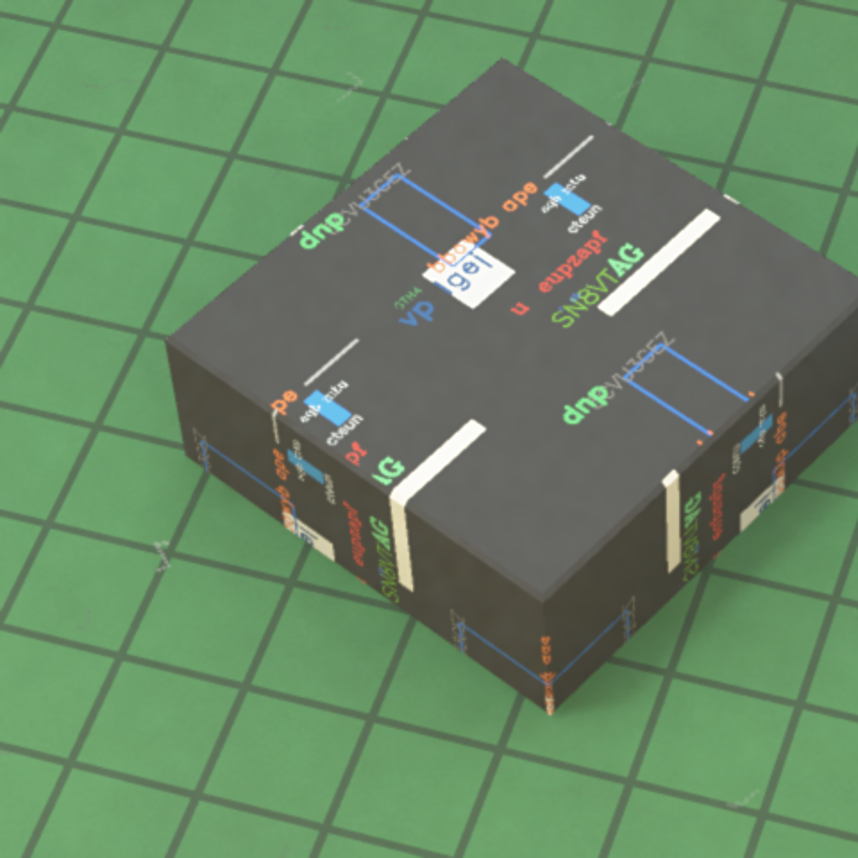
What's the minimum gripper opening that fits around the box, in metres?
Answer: Approximately 0.082 metres.
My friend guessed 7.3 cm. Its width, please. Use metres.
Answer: 0.082 metres wide.
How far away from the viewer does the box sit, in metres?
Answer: Estimated at 0.57 metres.
